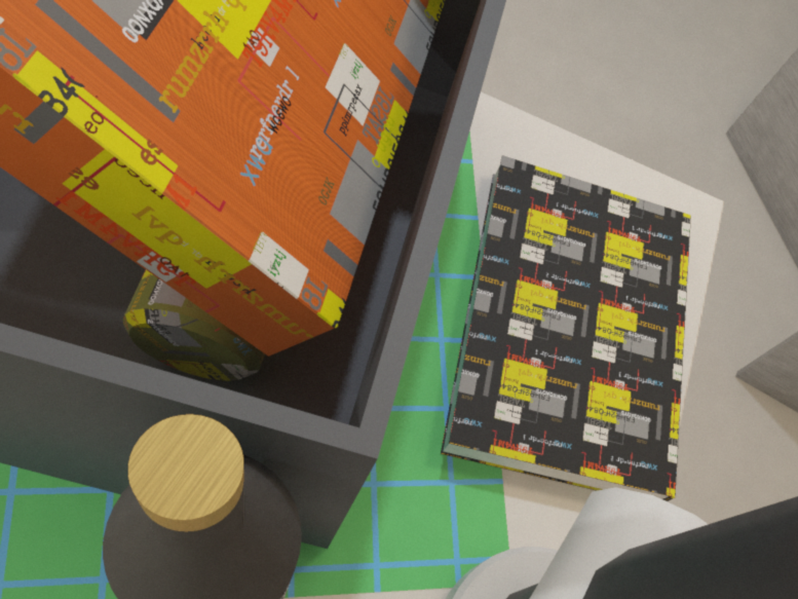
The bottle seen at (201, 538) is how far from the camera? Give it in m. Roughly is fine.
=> 0.25 meters
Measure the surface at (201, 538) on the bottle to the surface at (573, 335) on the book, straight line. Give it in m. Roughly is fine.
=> 0.39 meters
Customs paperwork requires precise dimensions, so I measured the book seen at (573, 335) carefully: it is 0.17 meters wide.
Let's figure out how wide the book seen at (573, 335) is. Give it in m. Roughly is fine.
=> 0.17 meters
